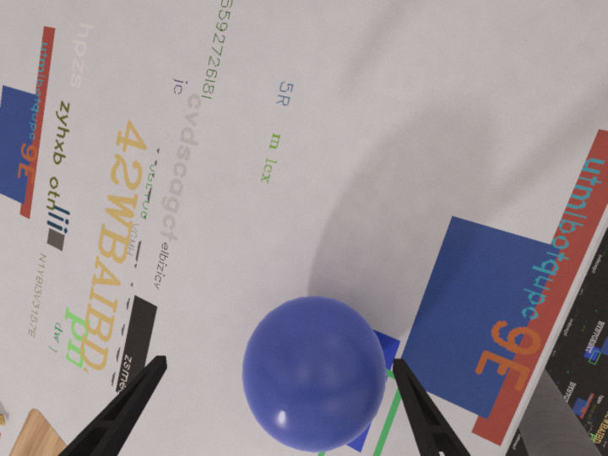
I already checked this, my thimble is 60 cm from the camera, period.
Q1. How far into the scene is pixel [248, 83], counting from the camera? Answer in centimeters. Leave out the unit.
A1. 17

